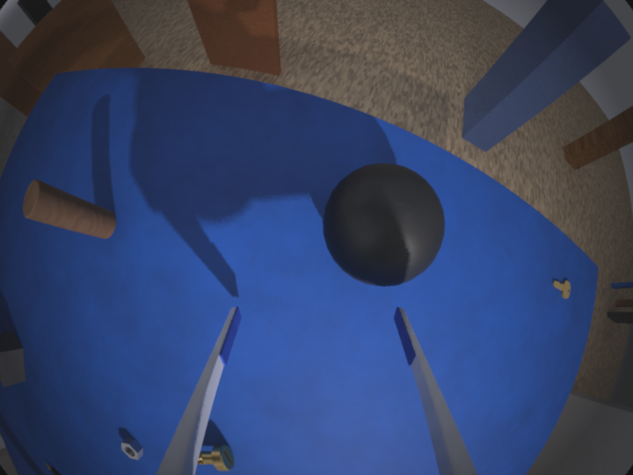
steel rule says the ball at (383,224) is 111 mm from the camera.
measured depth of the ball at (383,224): 111 mm
